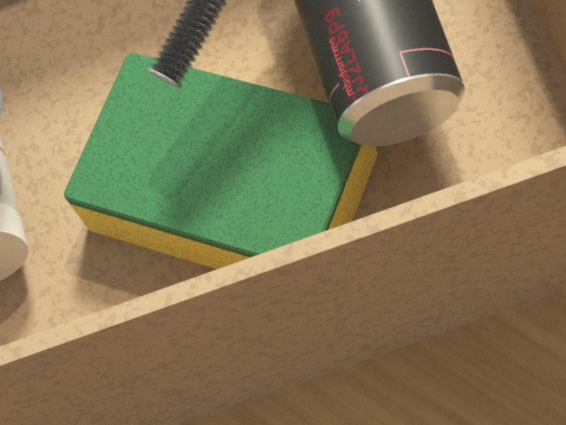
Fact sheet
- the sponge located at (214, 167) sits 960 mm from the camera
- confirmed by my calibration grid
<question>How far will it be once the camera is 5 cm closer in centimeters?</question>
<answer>91 cm</answer>
